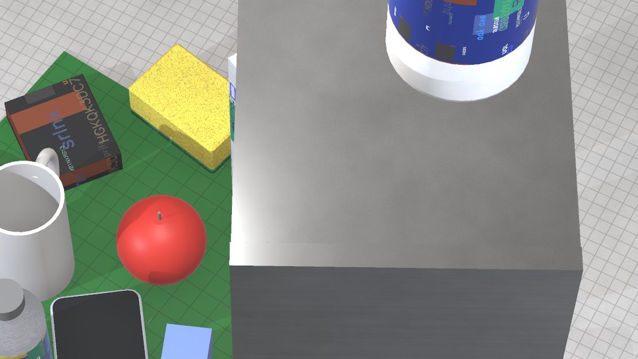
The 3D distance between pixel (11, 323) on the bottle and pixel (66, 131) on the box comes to 0.8 ft.
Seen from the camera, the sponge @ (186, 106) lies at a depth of 6.5 ft.
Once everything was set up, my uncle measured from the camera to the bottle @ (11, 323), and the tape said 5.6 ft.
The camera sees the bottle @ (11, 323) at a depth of 5.6 ft.
